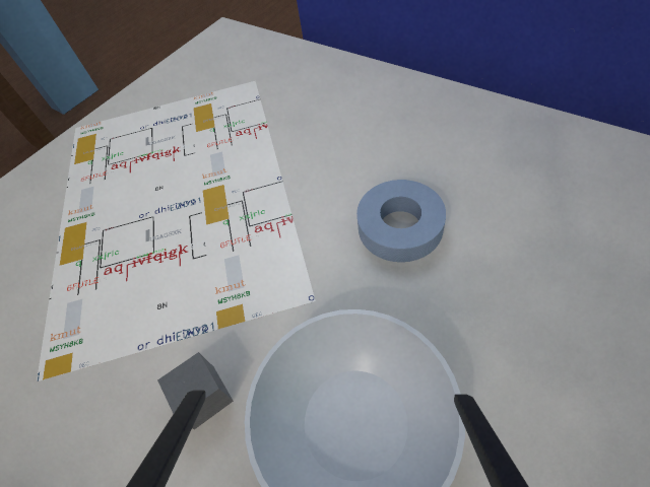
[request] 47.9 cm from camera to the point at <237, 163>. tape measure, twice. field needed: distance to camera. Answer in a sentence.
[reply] It's 47.9 cm away.
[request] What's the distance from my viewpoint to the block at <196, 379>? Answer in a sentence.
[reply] The camera is 30.4 cm from the block at <196, 379>.
